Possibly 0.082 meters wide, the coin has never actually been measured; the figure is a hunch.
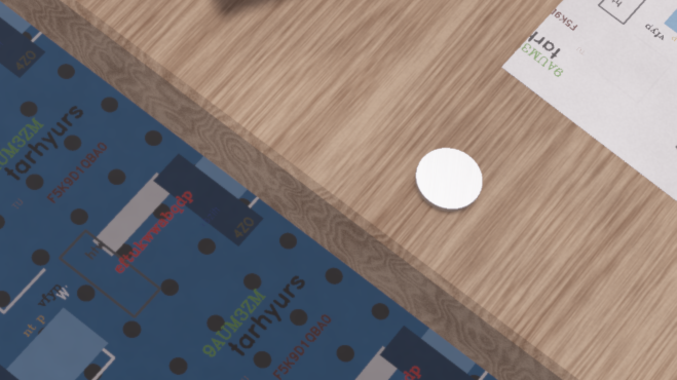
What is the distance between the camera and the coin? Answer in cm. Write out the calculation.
Real span ≈ 1.8 cm
Endpoints: (418, 164), (478, 194)
Apparent span = √((478 − 418)² + (194 − 164)²) = 67 px
Focal length ≈ 2010 px
Depth = focal length × real span ÷ apparent span = 2010 × 1.8 ÷ 67 = 54.0 cm
